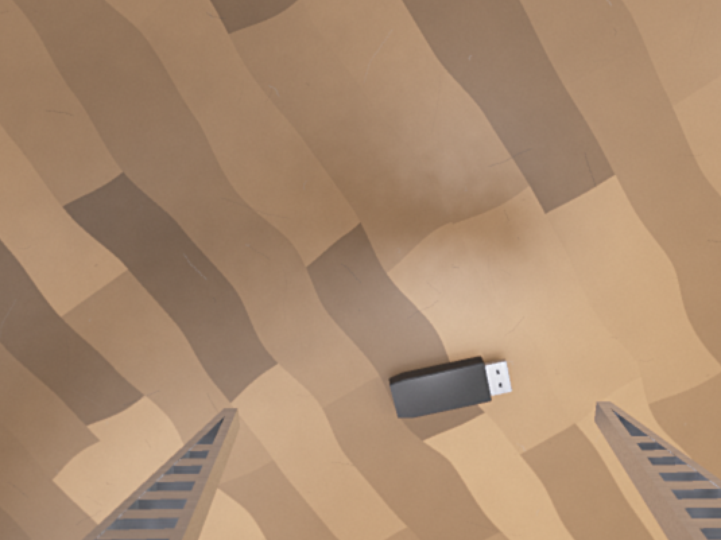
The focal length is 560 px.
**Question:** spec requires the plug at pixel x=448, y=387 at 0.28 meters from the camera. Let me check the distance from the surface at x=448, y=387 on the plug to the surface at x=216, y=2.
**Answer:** about 0.17 meters

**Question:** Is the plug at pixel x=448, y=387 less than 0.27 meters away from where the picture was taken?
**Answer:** yes

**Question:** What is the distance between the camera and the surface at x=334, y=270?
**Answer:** about 0.22 meters

